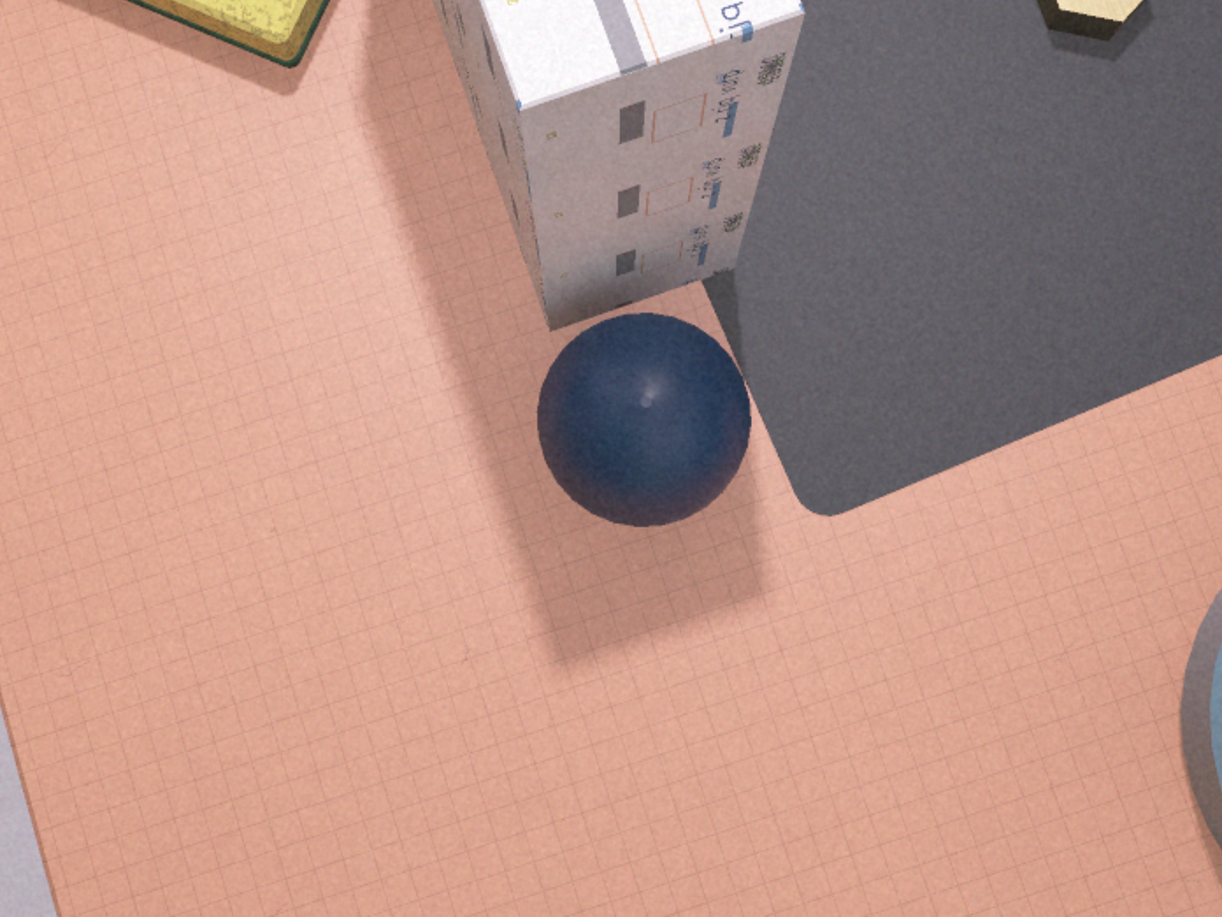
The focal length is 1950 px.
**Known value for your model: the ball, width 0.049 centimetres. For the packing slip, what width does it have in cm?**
About 5.8 centimetres, going by the photo. Is 0.049 centimetres a typo?

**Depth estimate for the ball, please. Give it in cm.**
51.6 centimetres from the camera.

